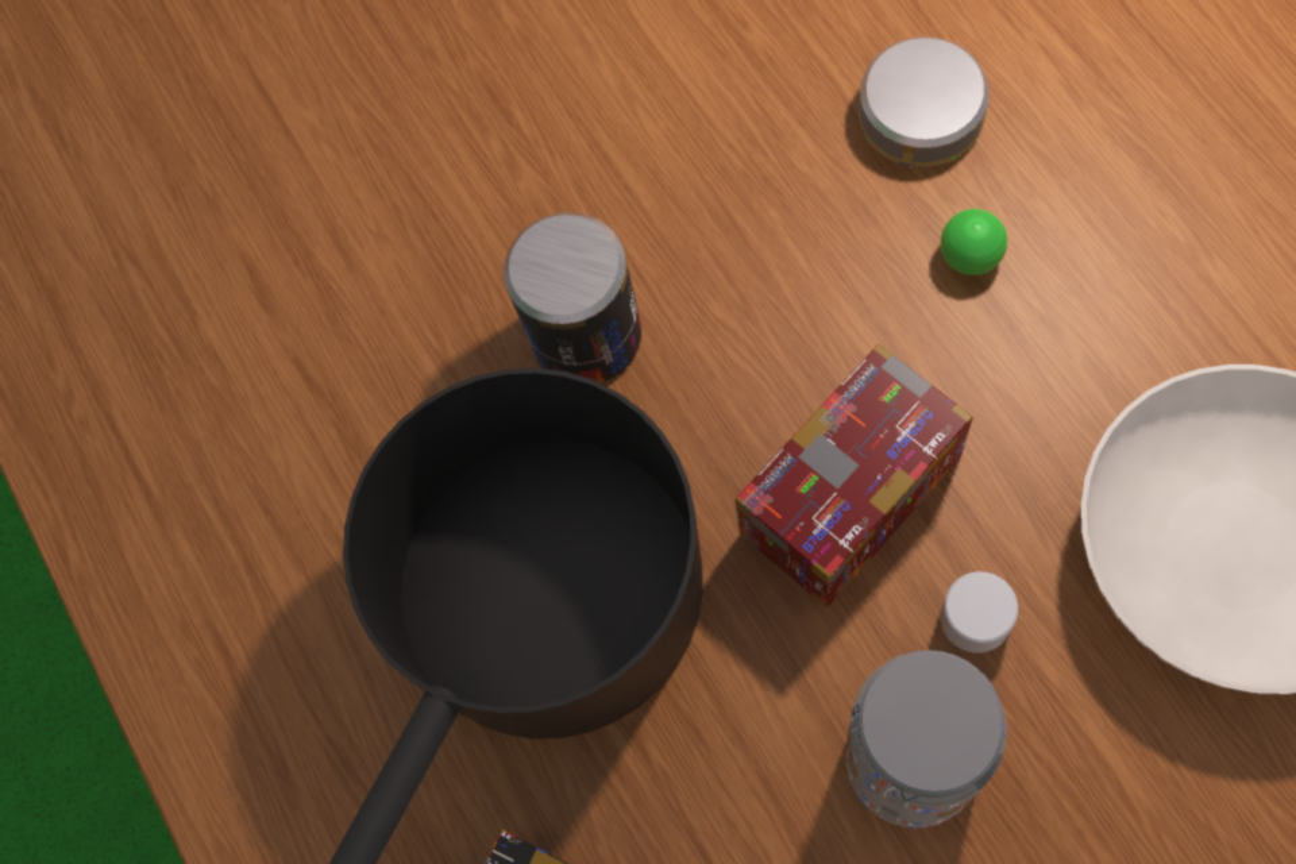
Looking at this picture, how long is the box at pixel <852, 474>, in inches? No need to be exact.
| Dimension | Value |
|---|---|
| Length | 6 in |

6 in.

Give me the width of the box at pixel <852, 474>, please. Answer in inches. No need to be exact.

4 in wide.

